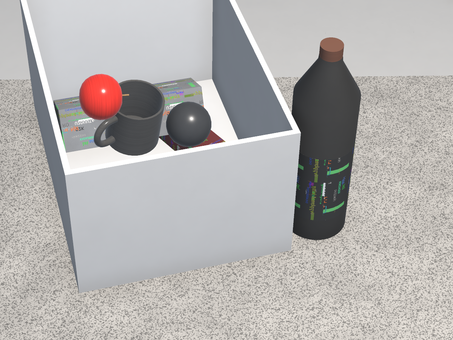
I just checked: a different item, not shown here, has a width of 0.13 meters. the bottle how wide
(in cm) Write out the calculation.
Distance from the camera ≈ 143.7 cm
Opposite edges: (300, 135), (355, 142)
Apparent size = √((355 - 300)² + (142 - 135)²) = 55 px
Focal length ≈ 1090 px
True size = distance from the camera · apparent size / focal length = 143.7 · 55 / 1090 = 7.3 cm
